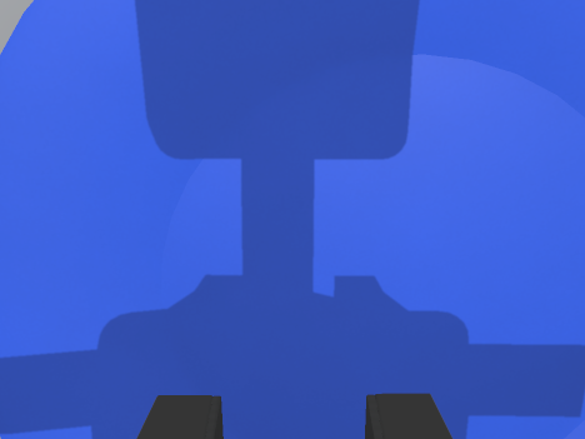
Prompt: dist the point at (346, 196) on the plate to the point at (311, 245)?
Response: About 0.6in

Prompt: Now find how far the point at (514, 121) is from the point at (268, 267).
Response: About 2.6in

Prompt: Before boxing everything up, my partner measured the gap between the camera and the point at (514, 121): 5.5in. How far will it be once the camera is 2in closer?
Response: 3.5in

